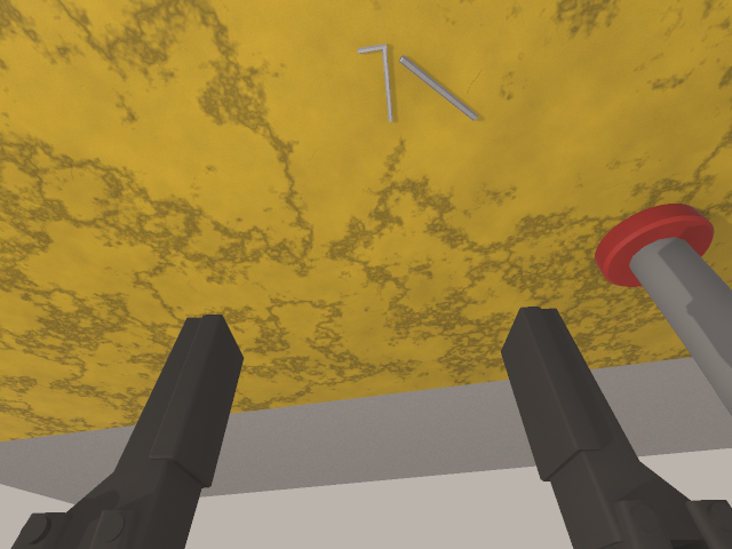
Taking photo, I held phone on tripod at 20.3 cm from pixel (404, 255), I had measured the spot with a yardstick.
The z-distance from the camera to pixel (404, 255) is 20.3 cm.
